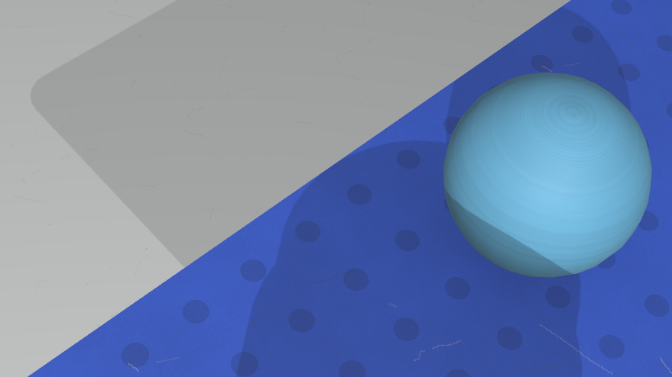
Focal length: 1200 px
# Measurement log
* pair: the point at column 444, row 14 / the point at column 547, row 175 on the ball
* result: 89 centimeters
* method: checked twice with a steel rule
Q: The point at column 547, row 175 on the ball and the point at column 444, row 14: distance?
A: 89 centimeters.
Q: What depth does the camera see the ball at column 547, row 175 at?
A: Around 25.9 centimeters.
